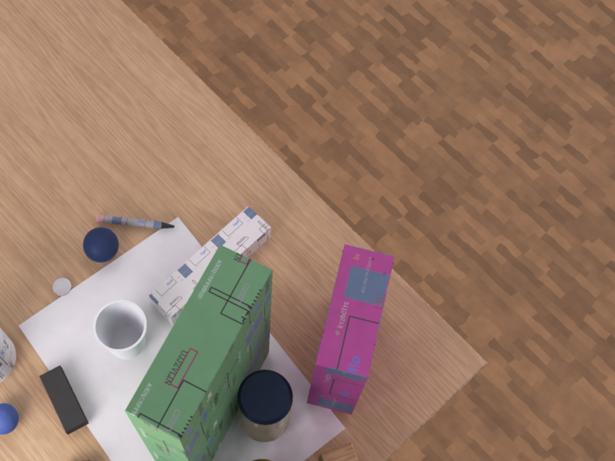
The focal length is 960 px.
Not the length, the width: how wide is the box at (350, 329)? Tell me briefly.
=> Around 0.06 m across.
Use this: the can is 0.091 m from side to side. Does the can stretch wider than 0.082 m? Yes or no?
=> yes
